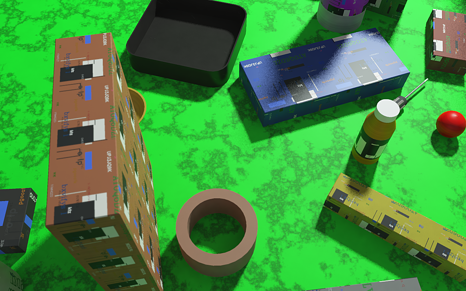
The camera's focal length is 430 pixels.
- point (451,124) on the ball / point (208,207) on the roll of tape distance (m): 0.39
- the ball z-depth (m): 0.65
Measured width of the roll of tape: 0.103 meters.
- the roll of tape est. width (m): 0.103
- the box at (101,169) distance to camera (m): 0.339
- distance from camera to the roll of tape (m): 0.584
